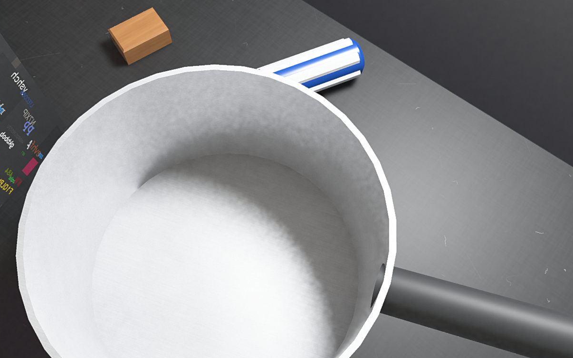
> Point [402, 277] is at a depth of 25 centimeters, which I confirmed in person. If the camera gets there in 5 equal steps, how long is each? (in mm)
Going by the figure you gave, it's 50 mm.
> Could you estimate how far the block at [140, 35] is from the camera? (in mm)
Depth: 397 mm.
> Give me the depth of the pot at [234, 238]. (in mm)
352 mm.
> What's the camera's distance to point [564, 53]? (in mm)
Depth: 562 mm.
